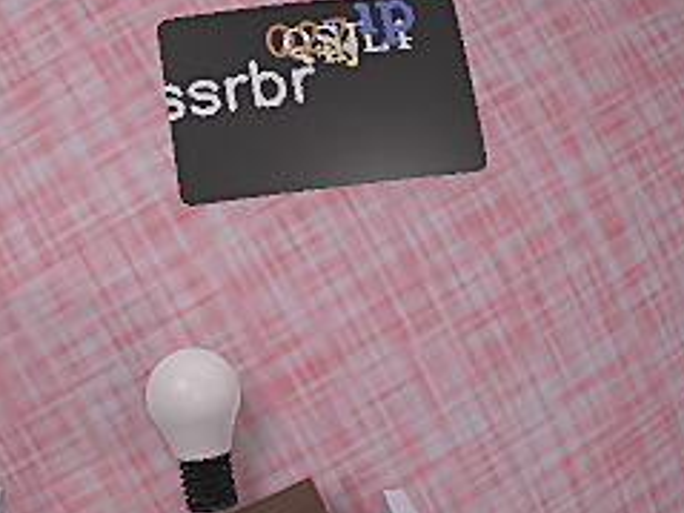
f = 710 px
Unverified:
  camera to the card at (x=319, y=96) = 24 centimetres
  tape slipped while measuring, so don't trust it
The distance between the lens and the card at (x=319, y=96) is 19 centimetres.
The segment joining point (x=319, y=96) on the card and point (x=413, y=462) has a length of 10 centimetres.
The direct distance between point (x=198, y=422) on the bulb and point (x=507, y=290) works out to 9 centimetres.
